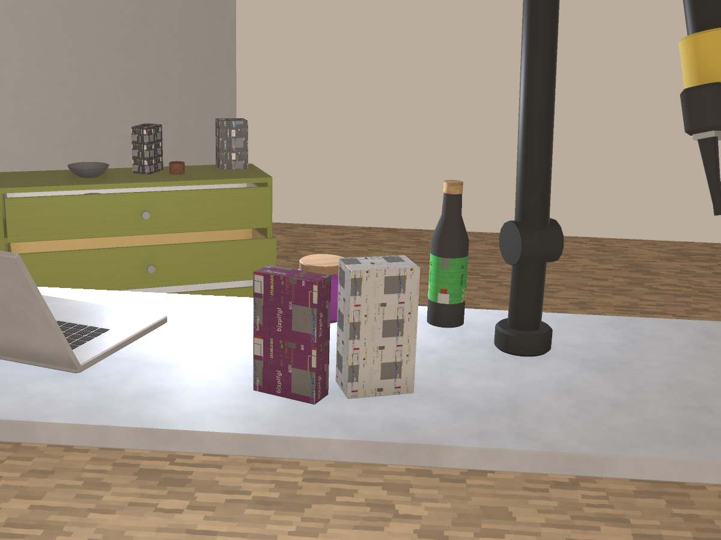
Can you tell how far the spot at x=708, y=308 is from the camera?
The spot at x=708, y=308 is at a depth of 4.614 meters.

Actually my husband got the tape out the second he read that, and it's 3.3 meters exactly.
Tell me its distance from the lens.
The depth at the spot at x=708, y=308 is 3.3 meters.

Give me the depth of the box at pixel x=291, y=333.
The box at pixel x=291, y=333 is at a depth of 0.885 meters.

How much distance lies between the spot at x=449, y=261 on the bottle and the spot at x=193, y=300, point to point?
From the spot at x=449, y=261 on the bottle to the spot at x=193, y=300 it is 0.317 meters.

